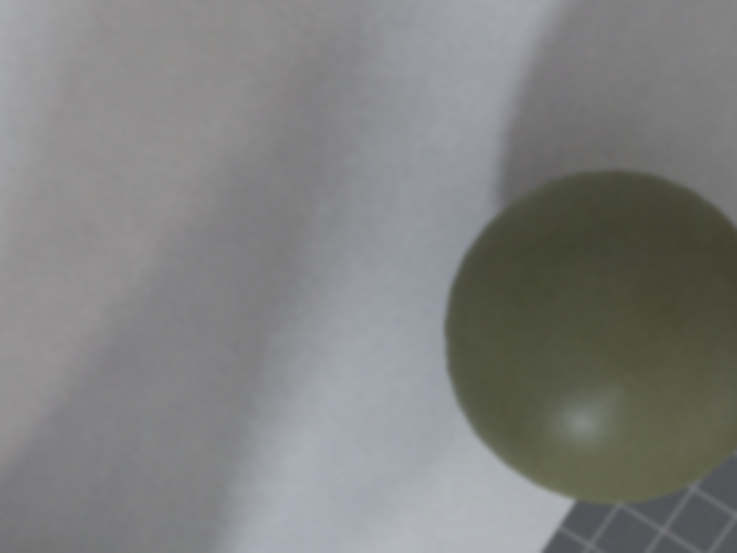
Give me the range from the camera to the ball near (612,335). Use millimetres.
281mm.
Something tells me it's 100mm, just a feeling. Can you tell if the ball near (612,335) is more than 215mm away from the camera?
Yes.
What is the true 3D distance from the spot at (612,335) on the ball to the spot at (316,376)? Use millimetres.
78mm.
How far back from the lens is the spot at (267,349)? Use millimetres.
340mm.
